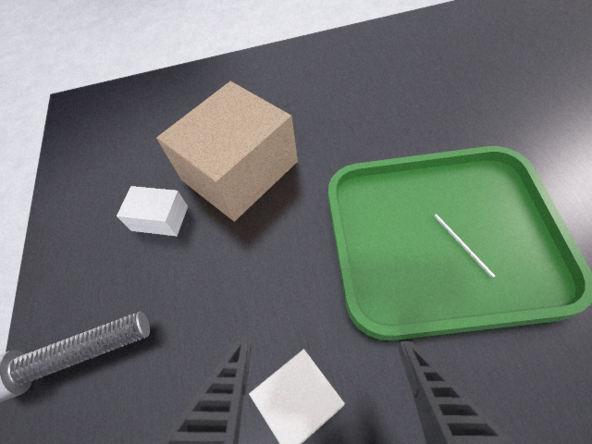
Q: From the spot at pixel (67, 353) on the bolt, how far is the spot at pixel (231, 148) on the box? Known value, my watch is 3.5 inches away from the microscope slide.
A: 7.3 inches
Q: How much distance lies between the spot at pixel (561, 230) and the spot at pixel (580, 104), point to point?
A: 6.5 inches
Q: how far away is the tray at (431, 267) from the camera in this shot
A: 10.9 inches
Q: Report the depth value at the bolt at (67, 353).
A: 9.8 inches
